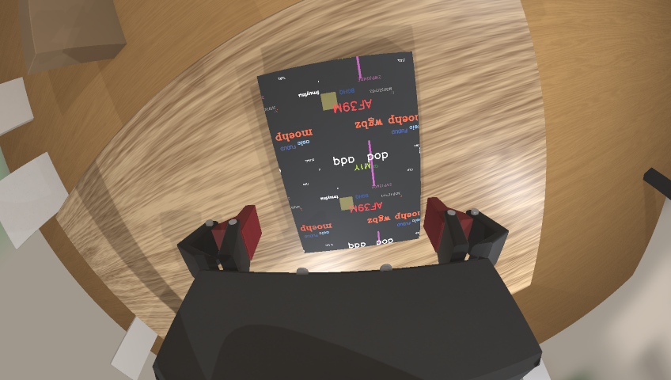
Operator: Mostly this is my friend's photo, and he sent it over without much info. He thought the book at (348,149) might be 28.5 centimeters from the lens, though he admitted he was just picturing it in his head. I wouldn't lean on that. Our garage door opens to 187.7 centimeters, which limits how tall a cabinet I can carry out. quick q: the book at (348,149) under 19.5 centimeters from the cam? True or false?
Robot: False.
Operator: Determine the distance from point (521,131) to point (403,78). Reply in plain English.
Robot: Going straight from point (521,131) to point (403,78) covers 16.4 centimeters.
